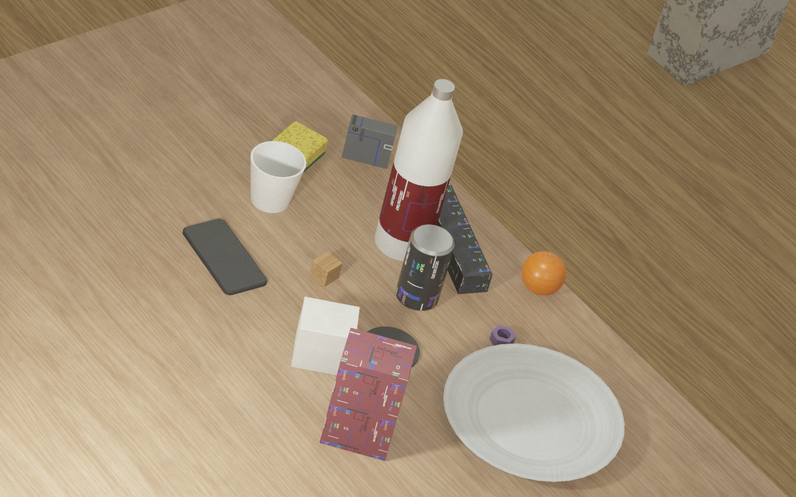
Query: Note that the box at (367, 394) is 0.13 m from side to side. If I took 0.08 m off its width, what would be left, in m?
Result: 0.05 m
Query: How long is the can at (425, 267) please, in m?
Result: about 0.19 m
